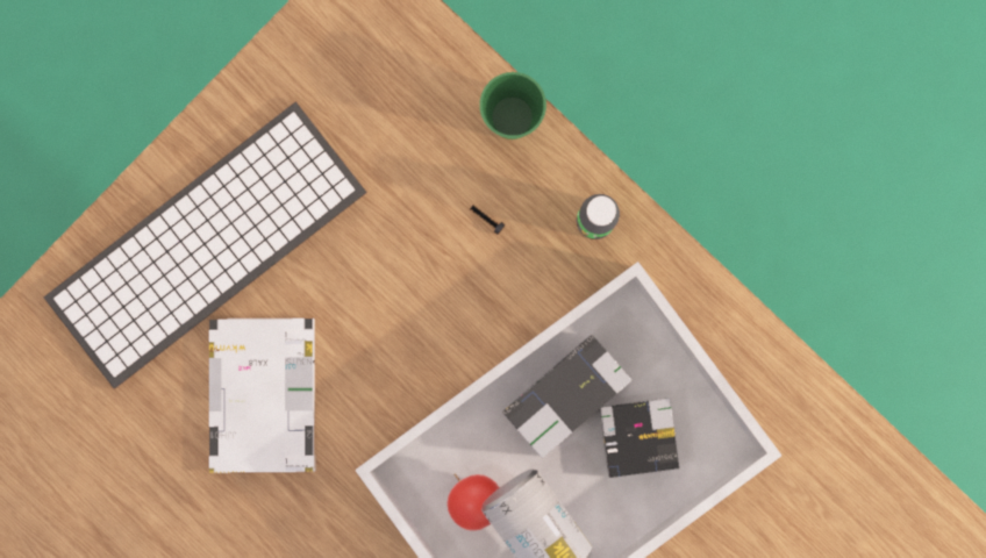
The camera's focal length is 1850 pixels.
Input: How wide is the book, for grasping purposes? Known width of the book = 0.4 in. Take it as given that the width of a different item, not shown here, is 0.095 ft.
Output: 0.4 in can't be right. It looks like about 0.4 ft.
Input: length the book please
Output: 0.6 ft.
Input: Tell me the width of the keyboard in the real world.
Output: 0.4 ft.
